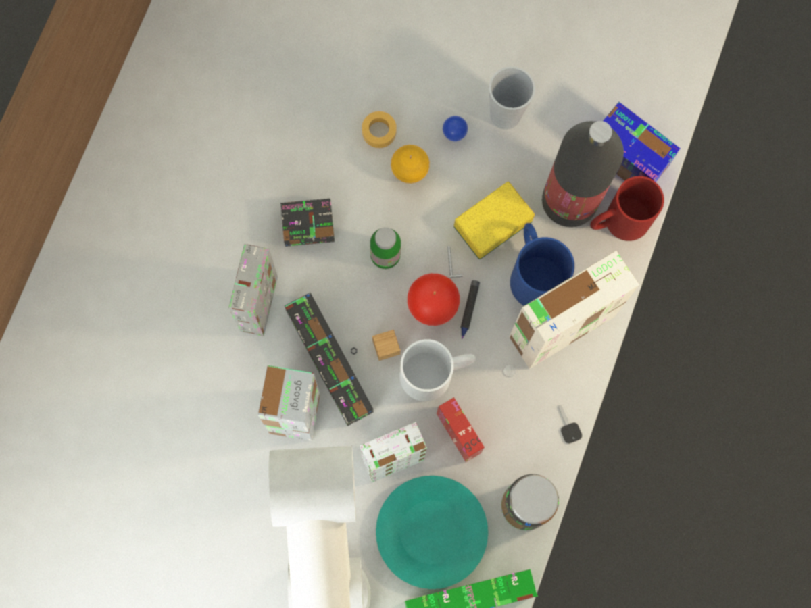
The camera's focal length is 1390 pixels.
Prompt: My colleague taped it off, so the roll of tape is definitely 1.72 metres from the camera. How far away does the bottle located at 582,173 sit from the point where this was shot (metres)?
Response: 1.52

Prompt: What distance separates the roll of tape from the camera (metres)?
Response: 1.72

